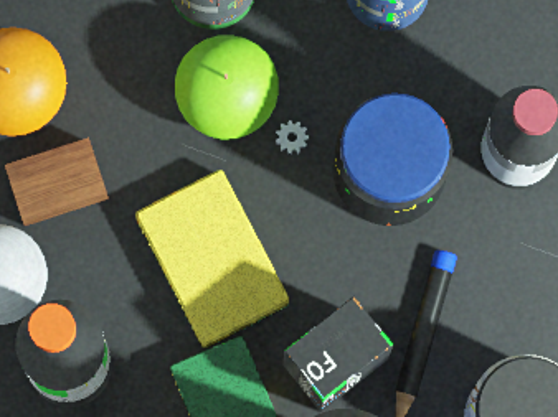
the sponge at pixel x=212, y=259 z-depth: 2.43 metres
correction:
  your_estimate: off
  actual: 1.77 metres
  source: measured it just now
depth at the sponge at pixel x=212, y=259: 1.77 metres
